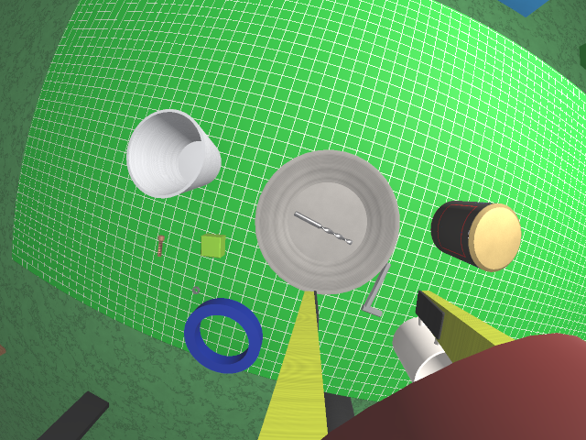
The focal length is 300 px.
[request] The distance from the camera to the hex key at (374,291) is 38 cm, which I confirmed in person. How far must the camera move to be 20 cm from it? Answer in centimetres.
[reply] 18 cm
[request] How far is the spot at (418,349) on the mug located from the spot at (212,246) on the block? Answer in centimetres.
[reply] approx. 28 cm
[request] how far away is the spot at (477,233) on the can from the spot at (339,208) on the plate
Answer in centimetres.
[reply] approx. 17 cm
